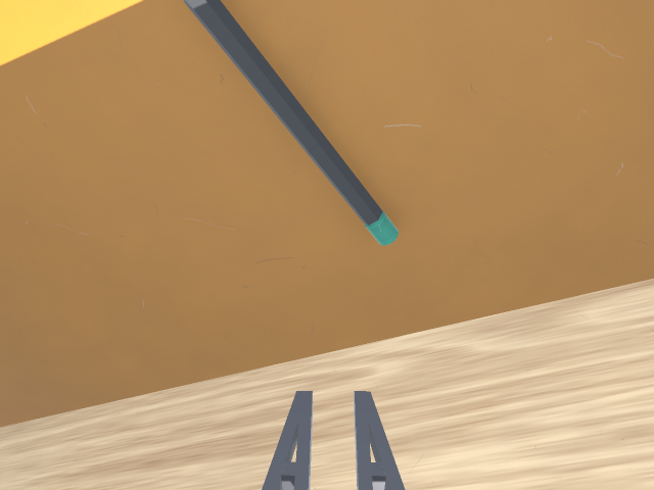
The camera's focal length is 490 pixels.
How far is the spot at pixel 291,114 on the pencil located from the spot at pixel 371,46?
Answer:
It comes to 3.9cm.
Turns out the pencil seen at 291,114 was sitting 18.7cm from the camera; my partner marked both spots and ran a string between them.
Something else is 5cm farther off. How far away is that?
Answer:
It works out to 23.7cm.
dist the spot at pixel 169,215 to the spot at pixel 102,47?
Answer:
I get 7.7cm.
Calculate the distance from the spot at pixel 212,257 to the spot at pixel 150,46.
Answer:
I get 10.2cm.
